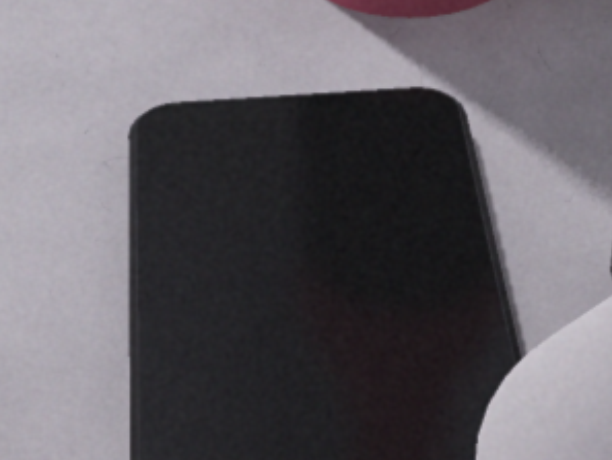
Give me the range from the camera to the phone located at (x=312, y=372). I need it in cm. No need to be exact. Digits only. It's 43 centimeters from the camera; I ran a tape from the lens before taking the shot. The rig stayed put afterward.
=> 43
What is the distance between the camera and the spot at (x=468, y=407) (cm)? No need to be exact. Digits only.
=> 42
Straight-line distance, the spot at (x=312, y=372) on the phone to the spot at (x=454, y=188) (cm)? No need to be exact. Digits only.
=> 8
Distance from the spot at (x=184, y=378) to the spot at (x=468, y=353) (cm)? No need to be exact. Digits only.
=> 7
